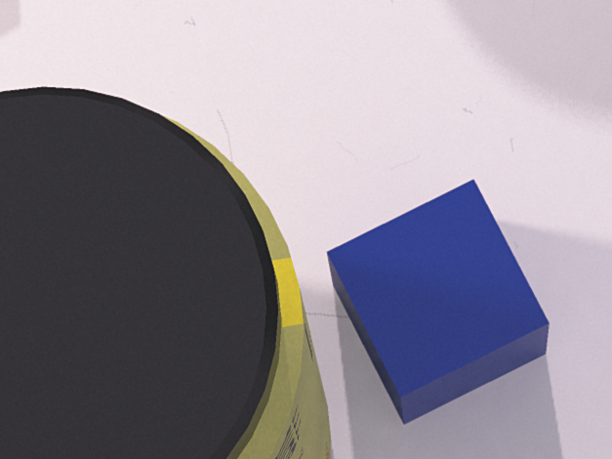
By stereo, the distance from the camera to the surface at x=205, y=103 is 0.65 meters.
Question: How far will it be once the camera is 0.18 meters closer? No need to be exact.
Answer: 0.47 meters

